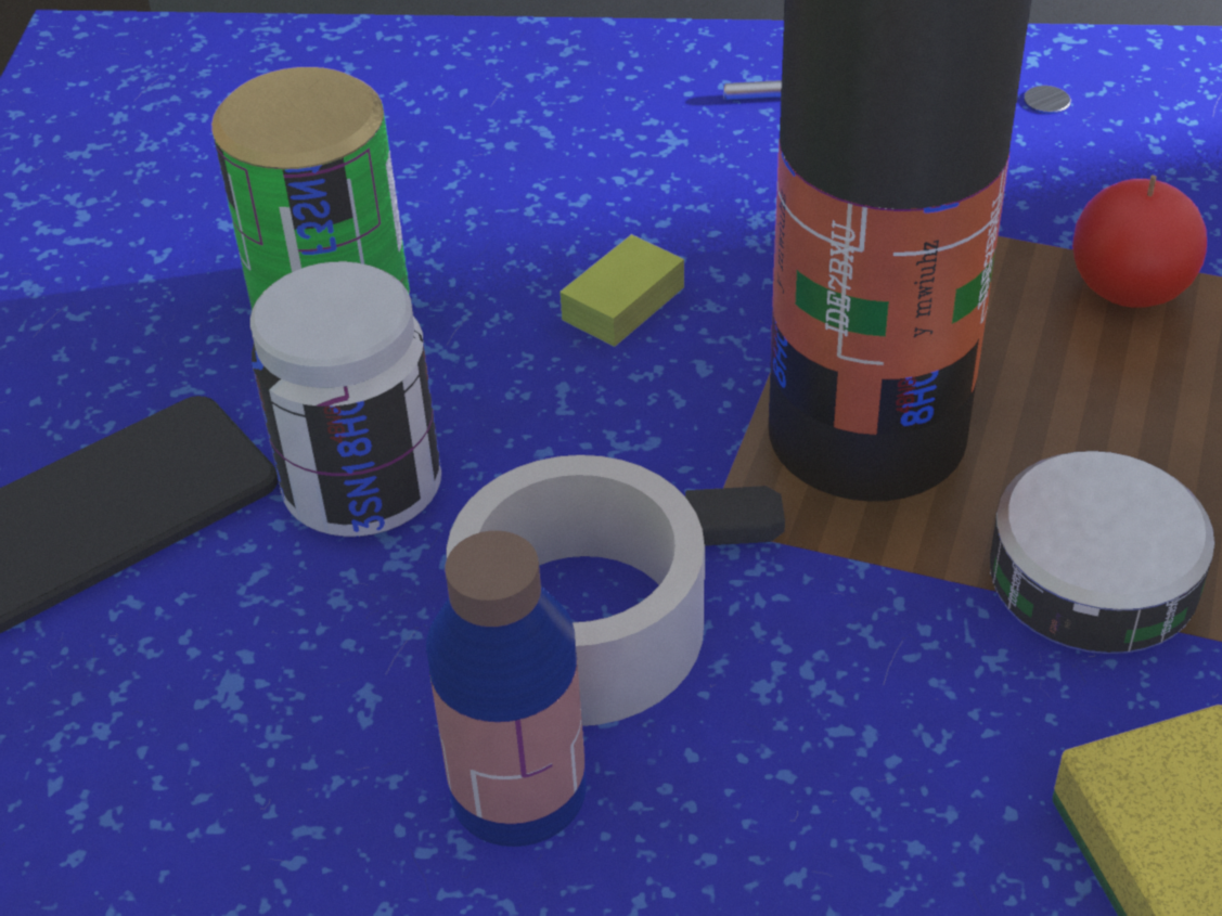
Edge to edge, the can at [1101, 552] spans 8.3 cm.
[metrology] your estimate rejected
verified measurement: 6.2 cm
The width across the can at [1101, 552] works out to 6.2 cm.
